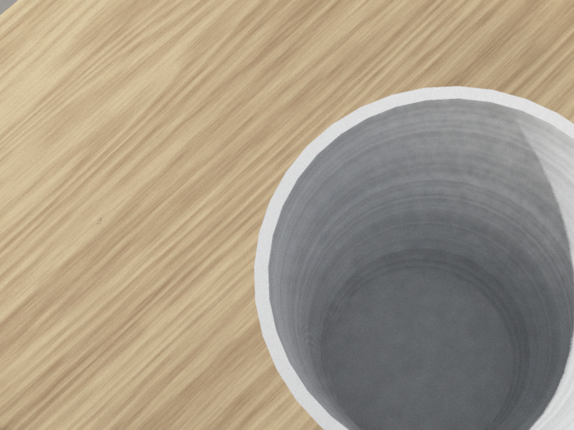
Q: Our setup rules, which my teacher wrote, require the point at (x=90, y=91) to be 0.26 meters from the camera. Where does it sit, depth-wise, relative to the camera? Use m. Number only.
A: 0.365
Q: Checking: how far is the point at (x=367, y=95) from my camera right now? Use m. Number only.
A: 0.362
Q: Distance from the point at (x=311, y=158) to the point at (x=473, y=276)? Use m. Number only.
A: 0.104
